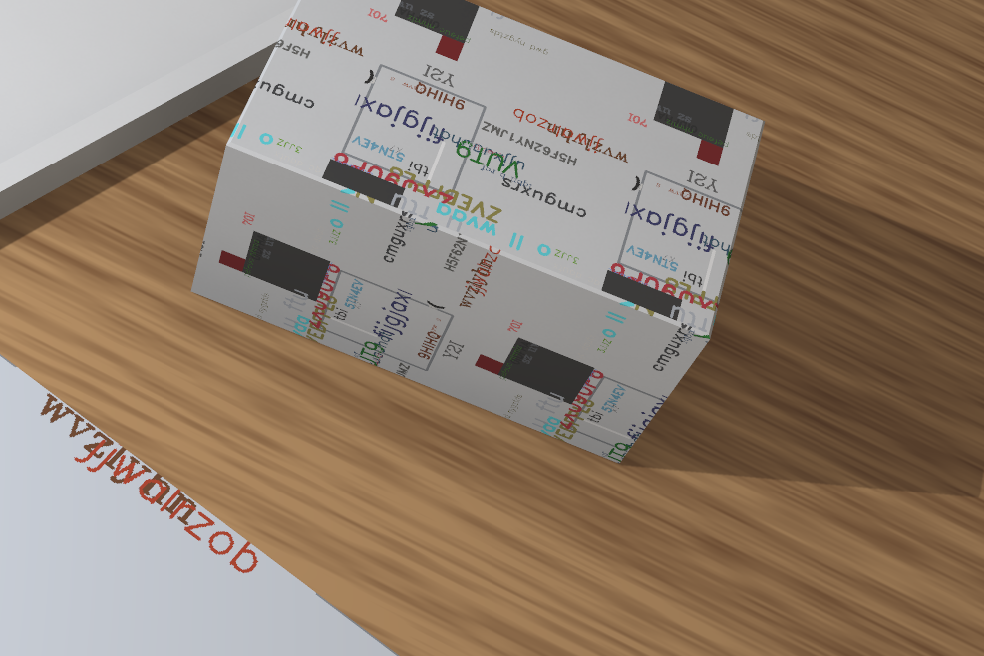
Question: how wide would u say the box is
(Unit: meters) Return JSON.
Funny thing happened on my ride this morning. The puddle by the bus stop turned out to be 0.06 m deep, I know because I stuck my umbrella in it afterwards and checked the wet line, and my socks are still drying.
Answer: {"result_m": 0.126}

